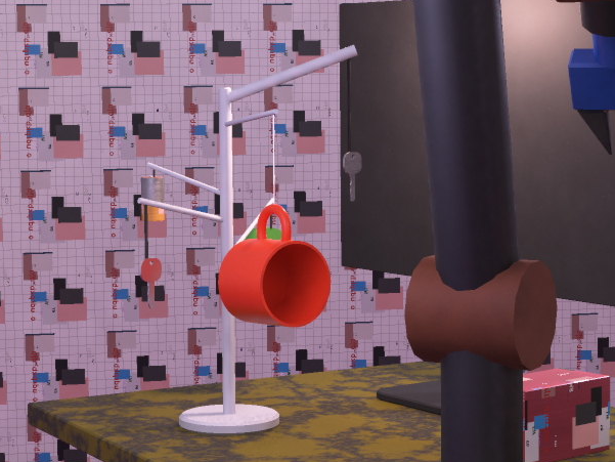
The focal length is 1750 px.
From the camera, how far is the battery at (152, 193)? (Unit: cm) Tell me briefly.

200 cm, roughly.

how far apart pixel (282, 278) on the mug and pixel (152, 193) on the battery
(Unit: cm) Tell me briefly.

Straight line: 24 cm.

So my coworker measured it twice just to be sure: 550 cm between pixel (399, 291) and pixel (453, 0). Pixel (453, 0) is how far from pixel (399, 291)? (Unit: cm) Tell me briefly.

Straight line: 550 cm.

